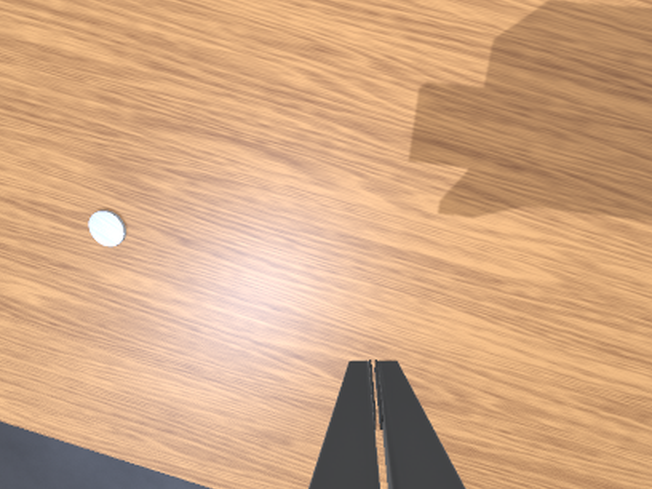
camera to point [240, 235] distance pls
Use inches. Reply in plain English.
It's about 7.9 inches away.
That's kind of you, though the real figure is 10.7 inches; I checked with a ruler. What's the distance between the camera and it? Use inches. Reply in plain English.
I'll go with the given 10.7 inches.
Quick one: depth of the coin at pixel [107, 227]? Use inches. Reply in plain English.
11.2 inches.
